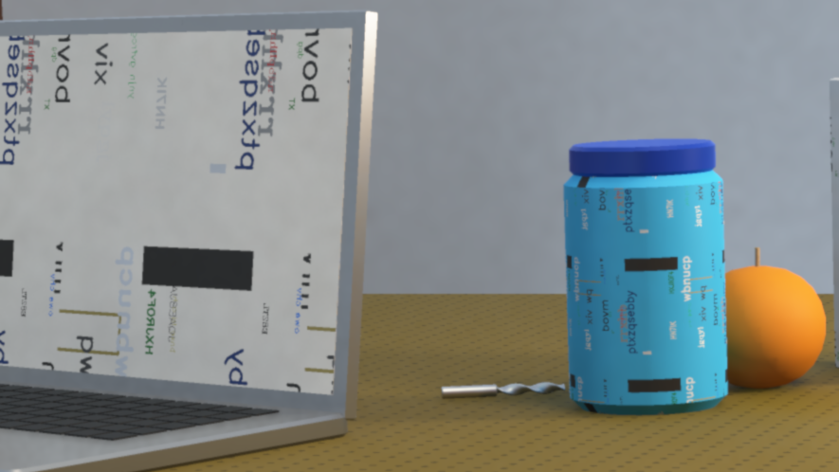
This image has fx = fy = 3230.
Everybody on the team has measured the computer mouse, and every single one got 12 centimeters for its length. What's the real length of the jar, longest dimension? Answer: I'd say 14 centimeters.
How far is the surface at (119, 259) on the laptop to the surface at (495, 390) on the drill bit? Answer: The distance is about 21 centimeters.
